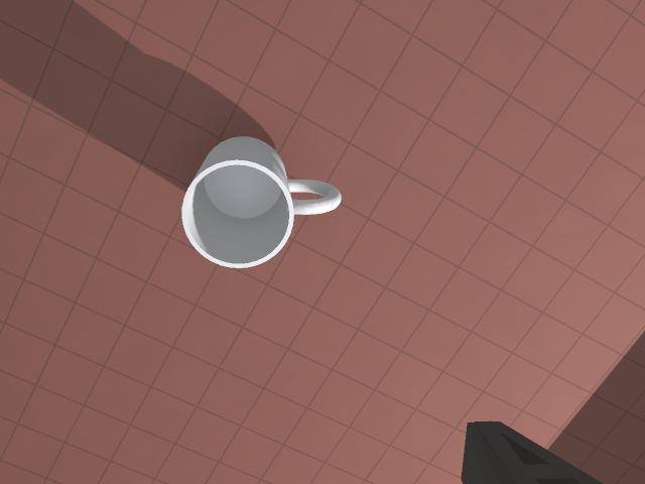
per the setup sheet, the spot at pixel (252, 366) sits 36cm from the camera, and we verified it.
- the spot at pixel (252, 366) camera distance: 36cm.
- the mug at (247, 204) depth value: 32cm.
